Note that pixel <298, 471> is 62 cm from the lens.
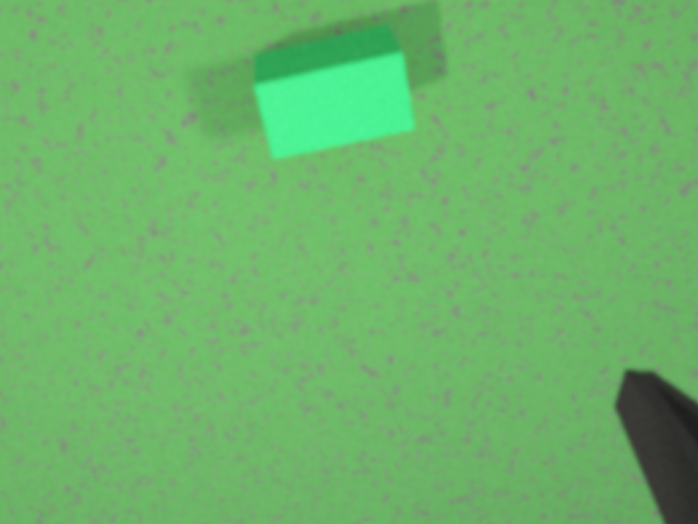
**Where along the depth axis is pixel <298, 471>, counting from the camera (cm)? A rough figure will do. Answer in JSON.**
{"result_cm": 62}

